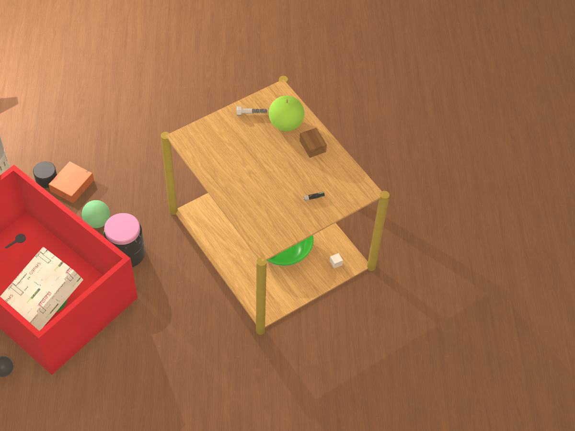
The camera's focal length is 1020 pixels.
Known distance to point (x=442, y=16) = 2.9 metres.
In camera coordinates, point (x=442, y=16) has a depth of 2.9 metres.
